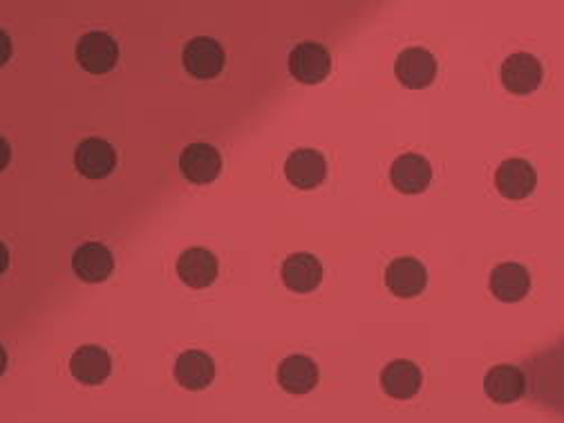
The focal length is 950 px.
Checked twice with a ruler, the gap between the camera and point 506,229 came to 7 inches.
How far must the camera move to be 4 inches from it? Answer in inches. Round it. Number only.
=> 3
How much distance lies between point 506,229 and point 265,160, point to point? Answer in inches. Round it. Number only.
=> 2
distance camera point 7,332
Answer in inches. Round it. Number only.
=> 8
